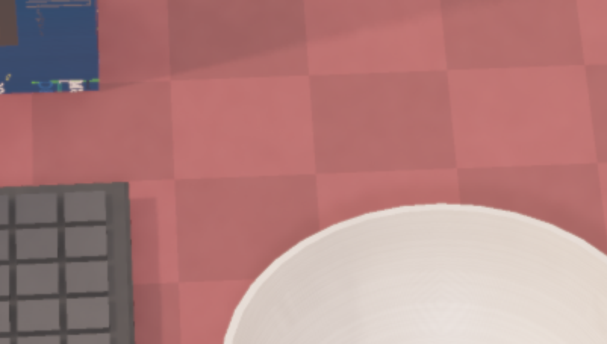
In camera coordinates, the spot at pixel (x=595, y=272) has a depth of 176 centimetres.
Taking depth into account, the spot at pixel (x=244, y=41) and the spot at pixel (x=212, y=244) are 12 centimetres apart.
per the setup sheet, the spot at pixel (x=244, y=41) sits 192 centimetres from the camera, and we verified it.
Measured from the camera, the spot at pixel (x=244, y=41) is 192 centimetres away.
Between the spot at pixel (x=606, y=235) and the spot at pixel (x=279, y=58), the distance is 16 centimetres.
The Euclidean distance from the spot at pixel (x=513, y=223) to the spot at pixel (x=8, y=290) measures 20 centimetres.
